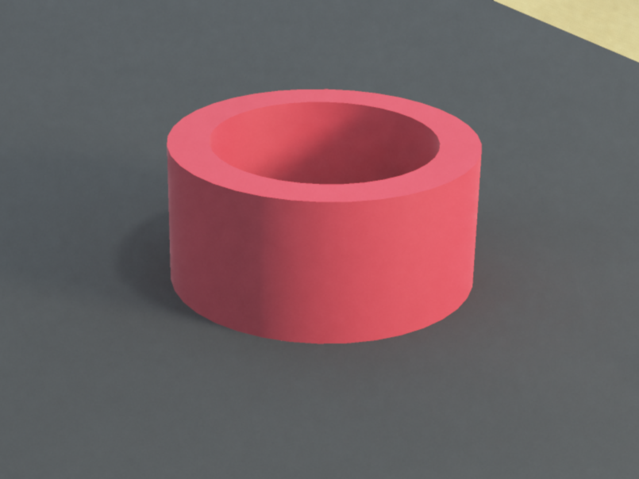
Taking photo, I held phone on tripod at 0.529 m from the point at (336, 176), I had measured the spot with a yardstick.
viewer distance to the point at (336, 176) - 0.529 m
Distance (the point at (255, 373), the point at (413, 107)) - 0.125 m
